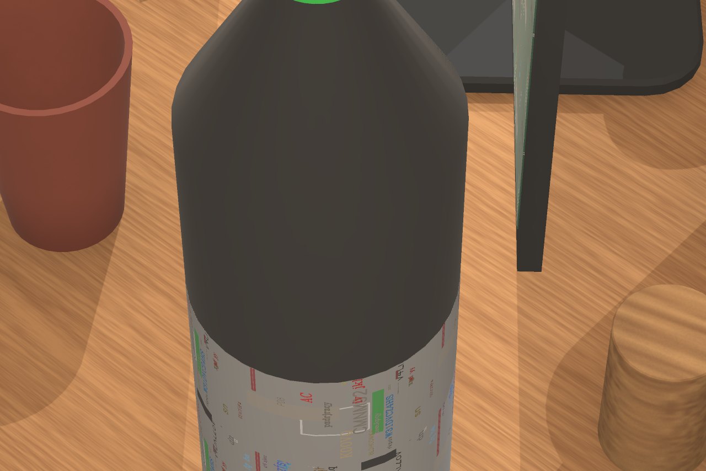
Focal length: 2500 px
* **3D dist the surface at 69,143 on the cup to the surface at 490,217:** 7.1 inches
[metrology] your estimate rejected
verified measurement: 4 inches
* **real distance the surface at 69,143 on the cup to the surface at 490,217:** 4 inches
